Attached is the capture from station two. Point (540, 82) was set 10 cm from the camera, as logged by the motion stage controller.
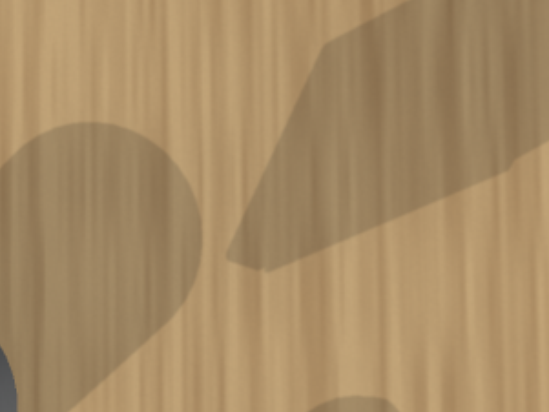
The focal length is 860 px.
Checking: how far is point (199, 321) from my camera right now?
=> approximately 10.4 cm
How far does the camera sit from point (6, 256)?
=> approximately 10.5 cm
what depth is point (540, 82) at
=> 10 cm
